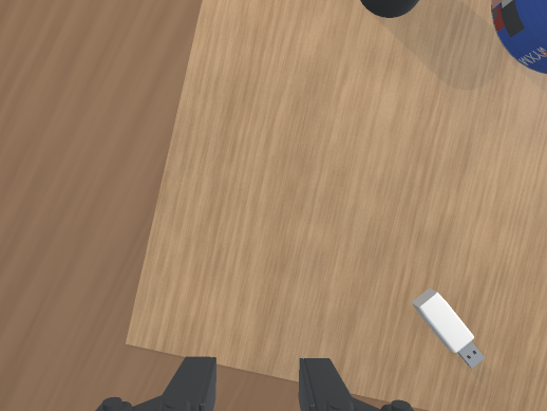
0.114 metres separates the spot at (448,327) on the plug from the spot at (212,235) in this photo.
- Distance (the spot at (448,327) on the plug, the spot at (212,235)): 0.114 metres
